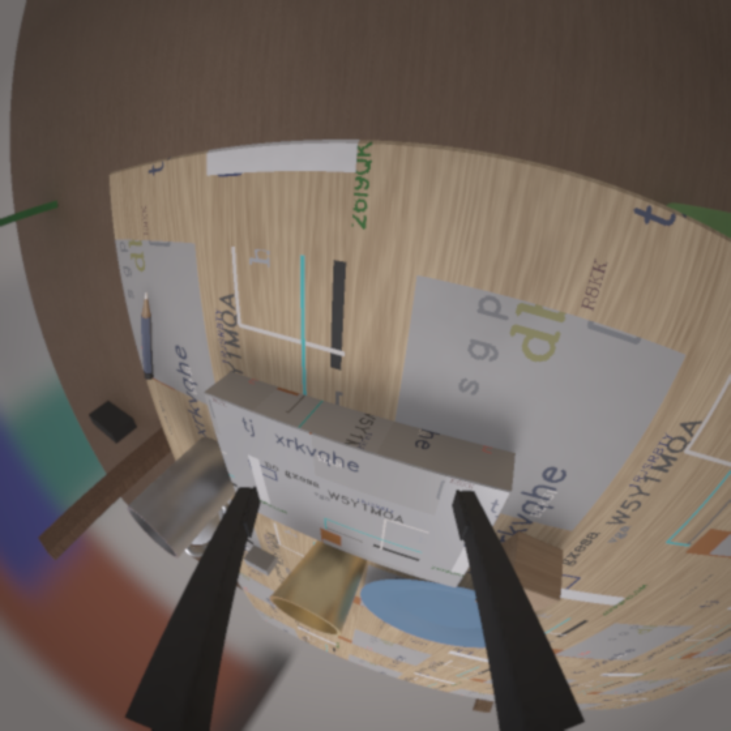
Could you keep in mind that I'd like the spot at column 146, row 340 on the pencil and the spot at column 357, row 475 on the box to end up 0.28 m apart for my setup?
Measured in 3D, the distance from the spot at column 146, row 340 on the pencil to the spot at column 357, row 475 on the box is 0.226 m.
